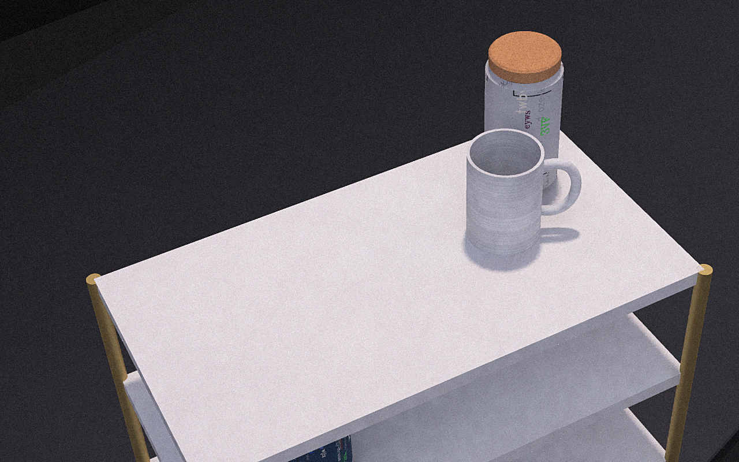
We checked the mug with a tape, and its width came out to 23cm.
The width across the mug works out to 23cm.
